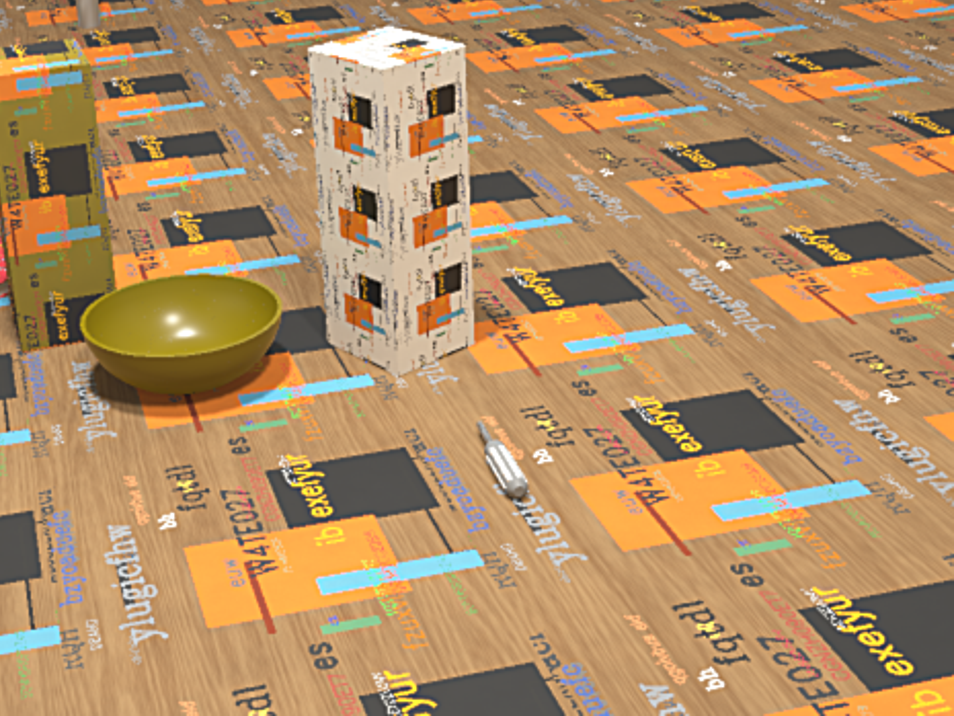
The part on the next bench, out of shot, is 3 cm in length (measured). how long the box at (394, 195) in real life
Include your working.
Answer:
Distance ≈ 109.4 cm
Endpoints: (385, 27), (397, 374)
Apparent span = √((397 - 385)² + (374 - 27)²) = 347 px
Focal length ≈ 1660 px
Real span = distance × apparent span / focal length = 109.4 × 347 / 1660 = 22.9 cm
